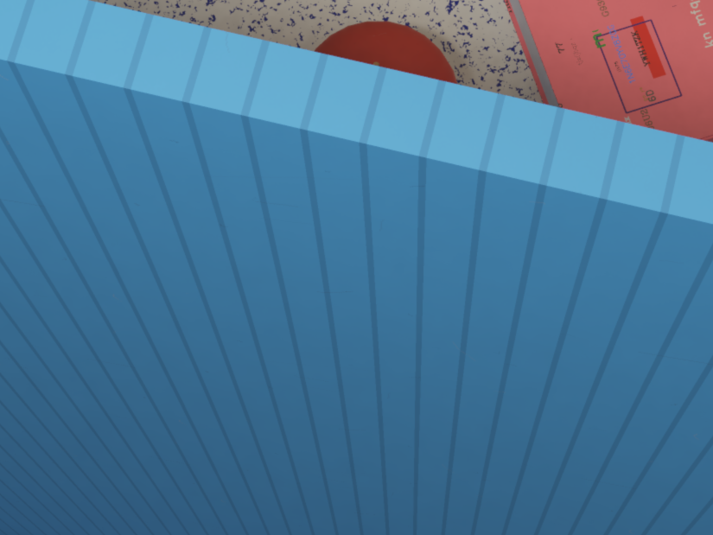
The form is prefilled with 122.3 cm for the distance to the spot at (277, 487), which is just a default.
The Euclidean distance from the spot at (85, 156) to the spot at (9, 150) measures 2.7 cm.
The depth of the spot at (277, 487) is 98.1 cm.
